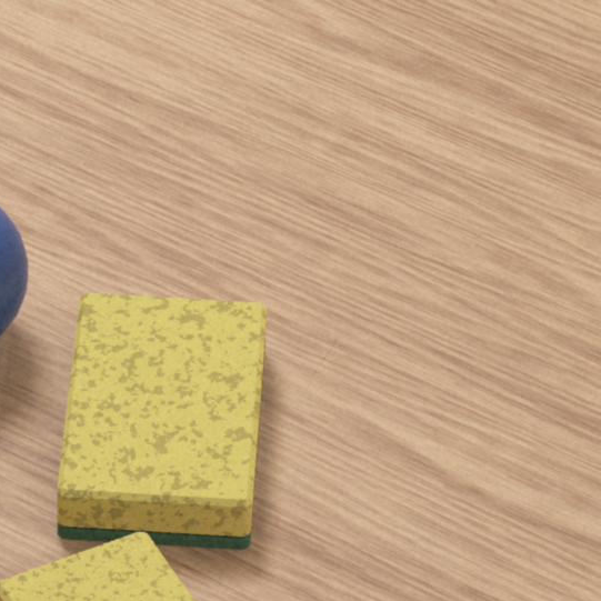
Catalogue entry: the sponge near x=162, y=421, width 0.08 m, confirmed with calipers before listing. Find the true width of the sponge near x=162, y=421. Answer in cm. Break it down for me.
Real span ≈ 8.0 cm (as stated)
Answer: 8.0 cm
